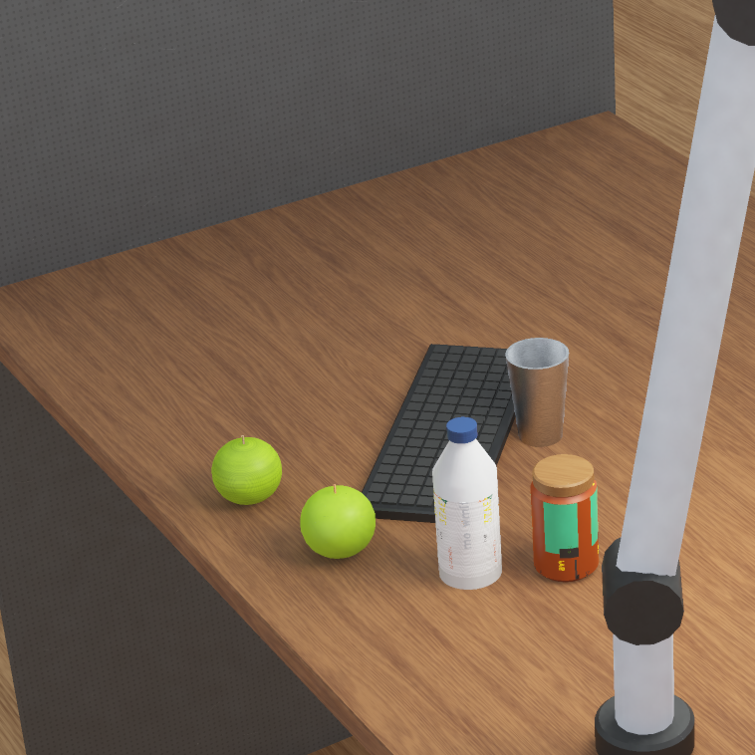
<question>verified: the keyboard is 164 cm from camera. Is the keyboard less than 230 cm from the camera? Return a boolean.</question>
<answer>True</answer>
